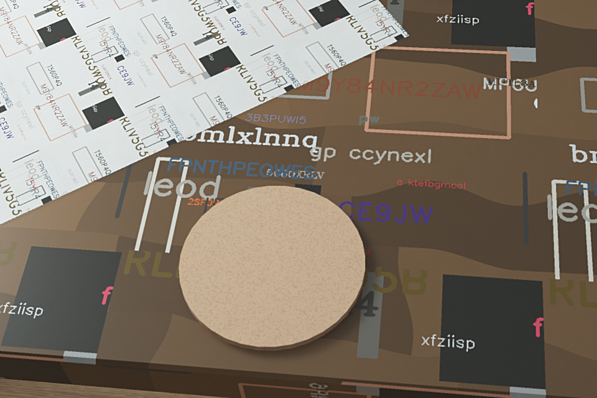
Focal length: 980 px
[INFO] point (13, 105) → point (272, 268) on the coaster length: 0.181 metres
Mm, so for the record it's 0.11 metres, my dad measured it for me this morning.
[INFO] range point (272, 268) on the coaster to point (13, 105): 0.11 metres
